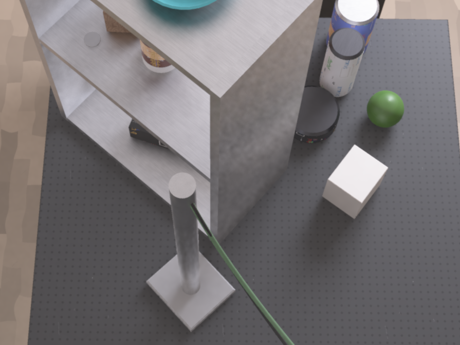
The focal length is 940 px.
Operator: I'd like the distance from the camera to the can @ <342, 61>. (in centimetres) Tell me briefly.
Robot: Estimated at 136 centimeters.
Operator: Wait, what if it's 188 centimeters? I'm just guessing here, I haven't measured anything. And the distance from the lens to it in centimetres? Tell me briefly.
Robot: Close to 136 centimeters.
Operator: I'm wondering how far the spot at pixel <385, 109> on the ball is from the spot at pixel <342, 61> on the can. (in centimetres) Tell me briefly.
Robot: Close to 11 centimeters.
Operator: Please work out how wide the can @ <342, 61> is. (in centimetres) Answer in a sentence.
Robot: I'd estimate 5 centimeters.
